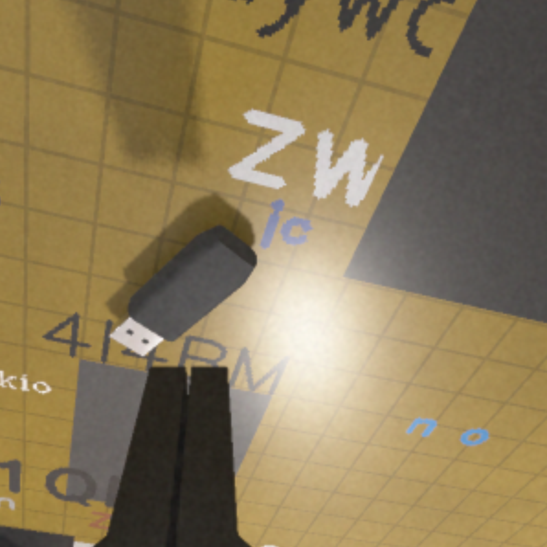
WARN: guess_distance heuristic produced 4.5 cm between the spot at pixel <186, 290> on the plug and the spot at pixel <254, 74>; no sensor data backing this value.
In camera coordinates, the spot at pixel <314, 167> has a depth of 12.7 cm.
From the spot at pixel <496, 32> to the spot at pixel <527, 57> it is 0.9 cm.
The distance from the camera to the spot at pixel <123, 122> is 11.9 cm.
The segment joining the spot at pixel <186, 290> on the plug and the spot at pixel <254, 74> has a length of 5.5 cm.
